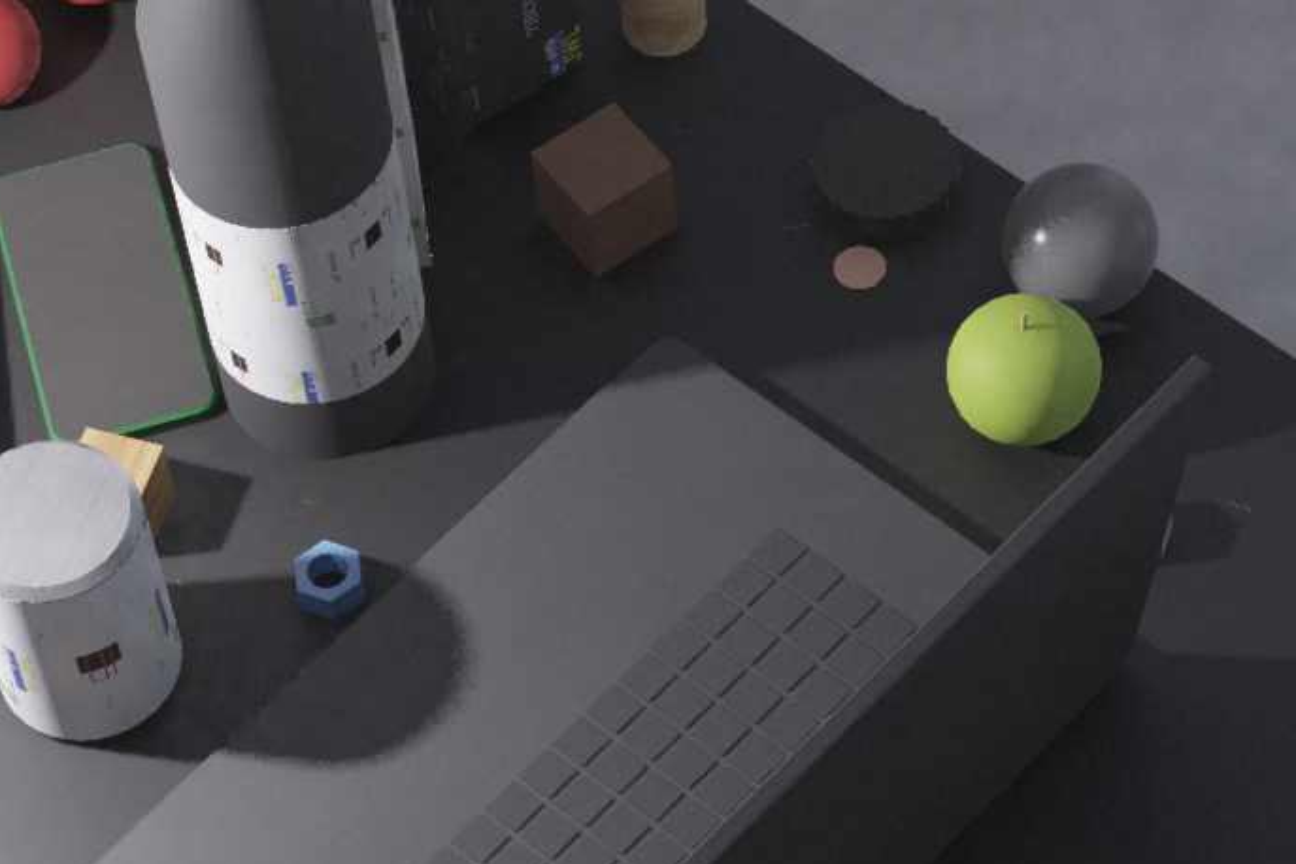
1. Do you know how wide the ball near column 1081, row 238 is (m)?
approx. 0.06 m
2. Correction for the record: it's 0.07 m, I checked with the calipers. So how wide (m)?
0.07 m
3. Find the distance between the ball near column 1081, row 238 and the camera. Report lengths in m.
approx. 2.19 m
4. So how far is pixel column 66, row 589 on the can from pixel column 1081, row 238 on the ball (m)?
approx. 0.5 m
